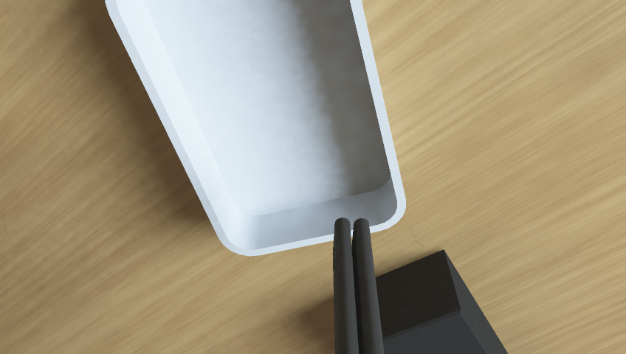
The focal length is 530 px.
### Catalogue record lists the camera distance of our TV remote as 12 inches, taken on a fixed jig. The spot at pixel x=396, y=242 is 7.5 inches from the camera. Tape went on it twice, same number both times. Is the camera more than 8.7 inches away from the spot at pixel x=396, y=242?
no

